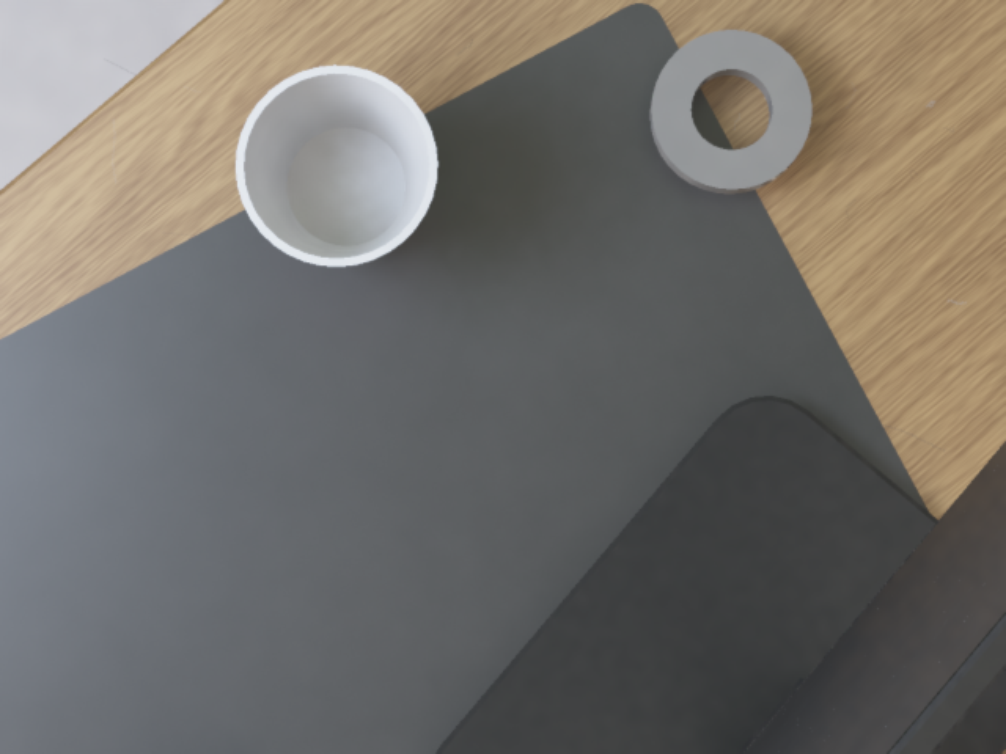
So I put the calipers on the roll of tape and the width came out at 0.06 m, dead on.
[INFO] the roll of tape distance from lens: 1.37 m.
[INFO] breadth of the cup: 0.07 m.
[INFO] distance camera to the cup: 1.38 m.
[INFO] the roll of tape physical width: 0.06 m.
